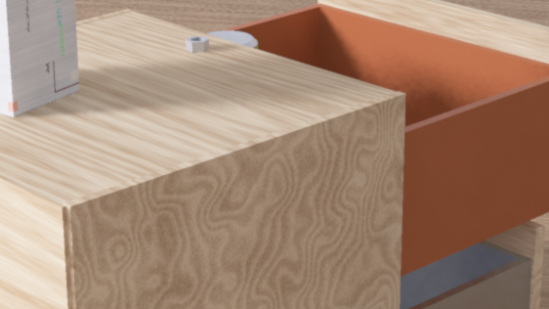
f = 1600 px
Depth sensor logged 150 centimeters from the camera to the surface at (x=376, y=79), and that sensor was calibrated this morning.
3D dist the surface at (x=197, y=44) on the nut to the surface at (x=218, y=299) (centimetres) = 25.9
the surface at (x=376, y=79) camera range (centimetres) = 150
